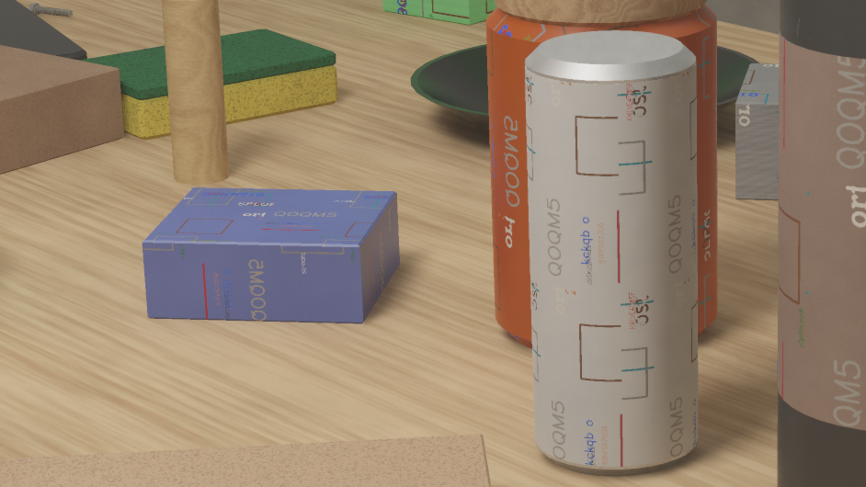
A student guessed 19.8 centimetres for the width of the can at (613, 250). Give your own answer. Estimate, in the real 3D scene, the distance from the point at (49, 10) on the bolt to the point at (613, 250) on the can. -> 75 centimetres.
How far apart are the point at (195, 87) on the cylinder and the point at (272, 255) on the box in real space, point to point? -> 19.4 centimetres.
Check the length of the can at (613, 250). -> 14 centimetres.
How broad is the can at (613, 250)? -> 5.2 centimetres.
